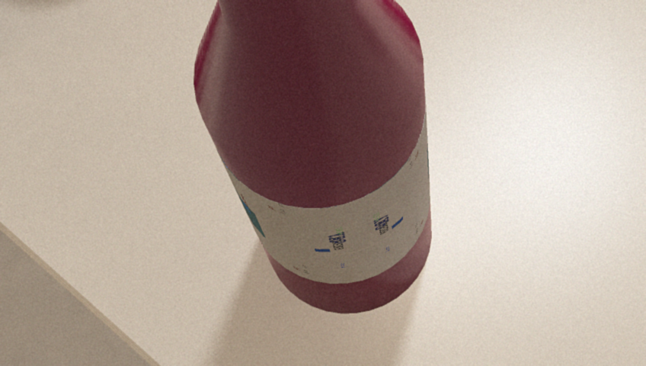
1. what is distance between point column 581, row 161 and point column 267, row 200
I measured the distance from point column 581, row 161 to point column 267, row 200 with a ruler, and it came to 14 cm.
A straight line from point column 581, row 161 to point column 267, row 200 would be 14 cm long.
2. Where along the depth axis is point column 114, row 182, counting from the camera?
Point column 114, row 182 is at a depth of 41.8 cm.
